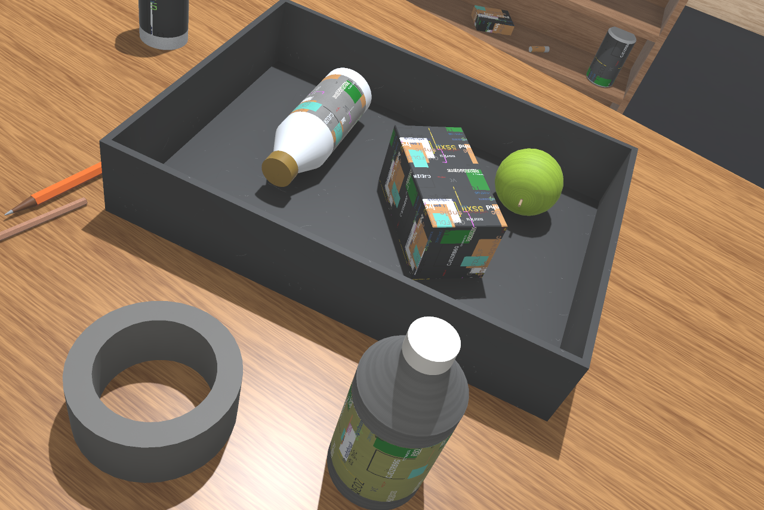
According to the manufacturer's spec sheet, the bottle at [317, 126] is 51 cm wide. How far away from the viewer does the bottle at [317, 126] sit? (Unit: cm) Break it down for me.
51 cm can't be right, so I'll go by the picture.
Real size ≈ 5.1 cm
Edges: (294, 109), (335, 147)
Apparent size = √((335 − 294)² + (147 − 109)²) = 56 px
Focal length ≈ 700 px
Depth = focal length × real size / apparent size = 700 × 5.1 / 56 = 63.7 cm
